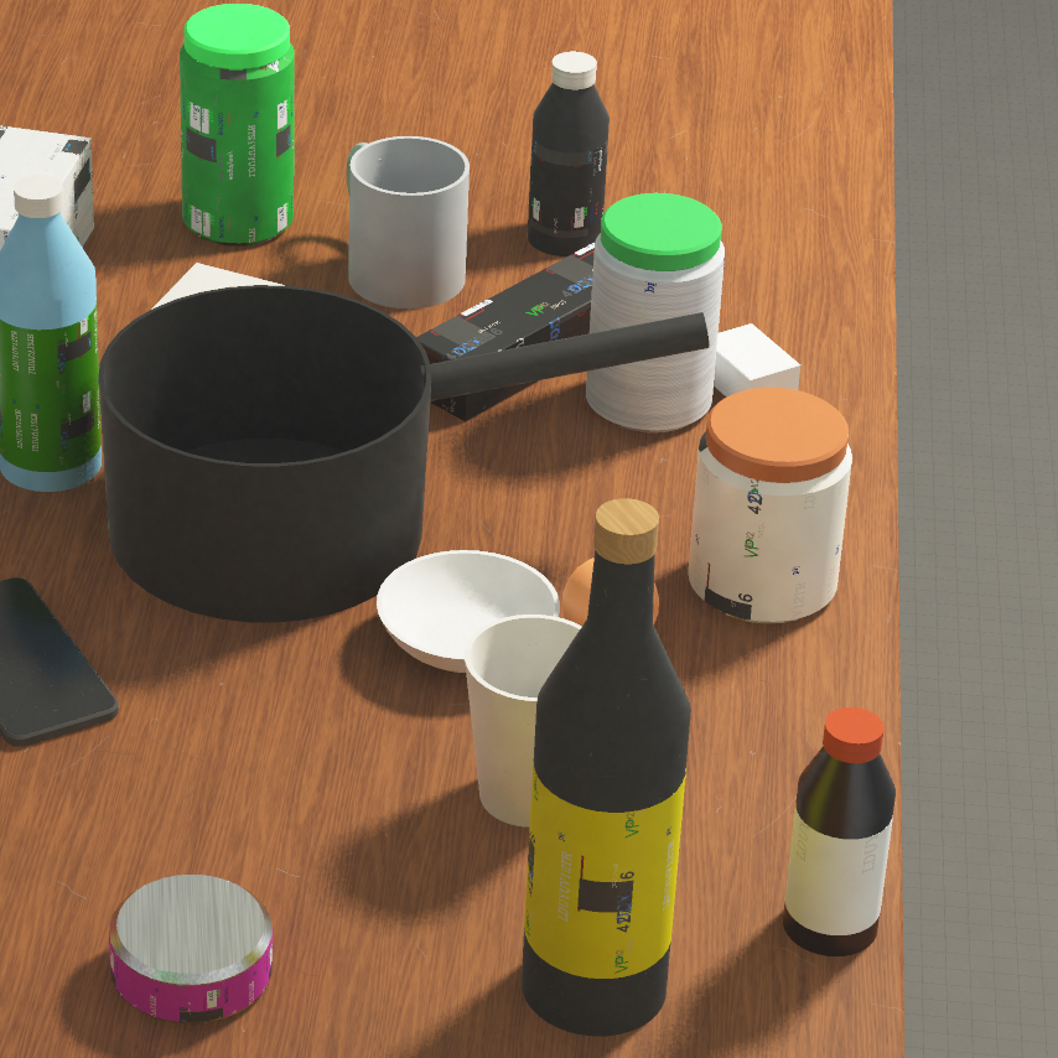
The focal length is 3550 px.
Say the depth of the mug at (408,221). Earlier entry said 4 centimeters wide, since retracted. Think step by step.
Real size ~ 7.8 cm
Endpoints: (349, 222), (466, 222)
Size in the image = 466 - 349 = 117 px
Distance = focal length * real size / size in the image = 3550 * 7.8 / 117 = 236.7 cm
